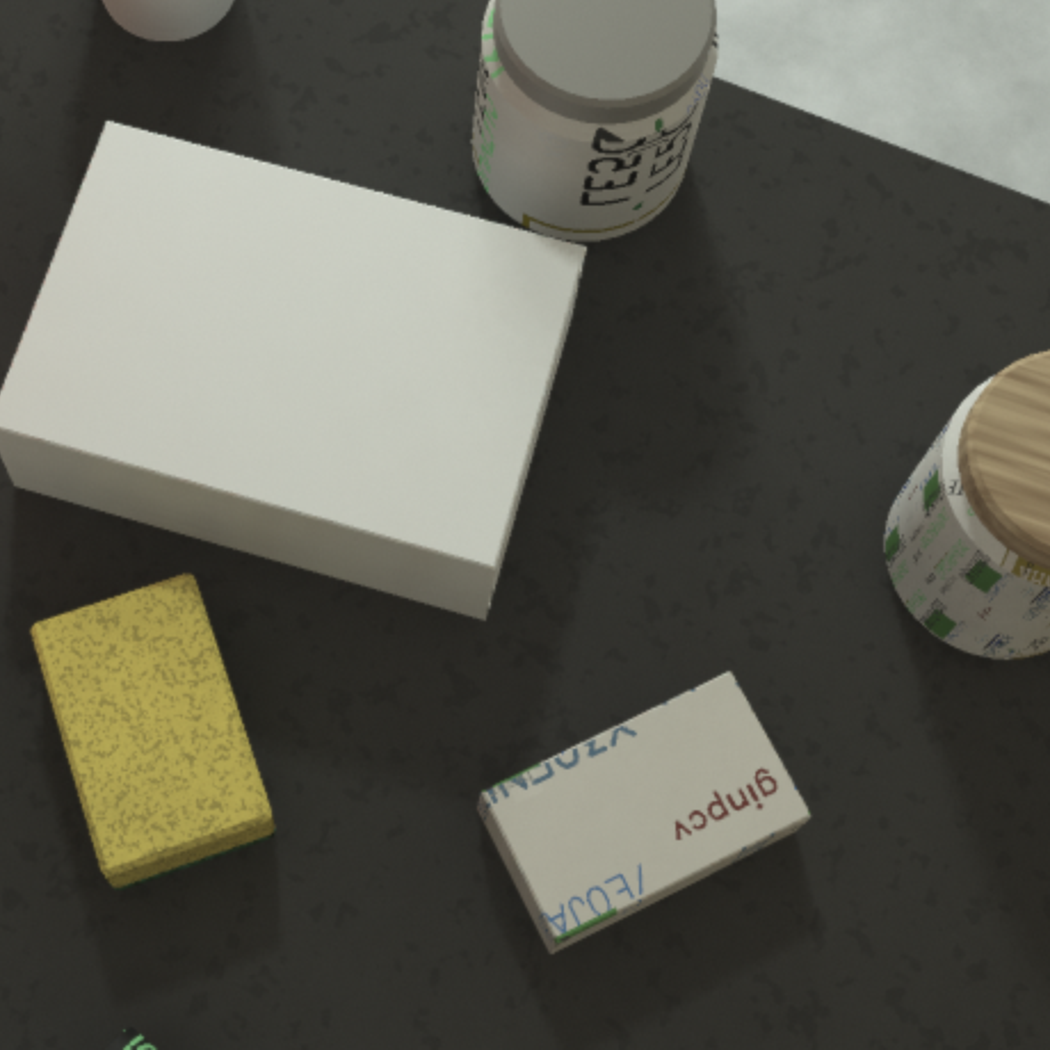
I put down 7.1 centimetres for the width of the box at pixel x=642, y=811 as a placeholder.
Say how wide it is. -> 5.3 centimetres
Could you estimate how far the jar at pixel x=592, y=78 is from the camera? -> 69.8 centimetres
